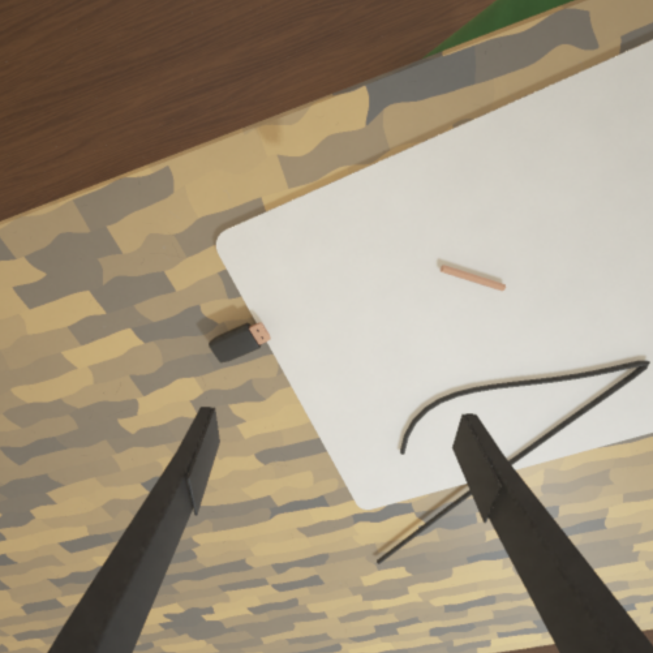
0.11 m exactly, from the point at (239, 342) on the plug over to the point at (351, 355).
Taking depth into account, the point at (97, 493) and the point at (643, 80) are 0.67 m apart.
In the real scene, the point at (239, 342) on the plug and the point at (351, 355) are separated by 0.11 m, point to point.
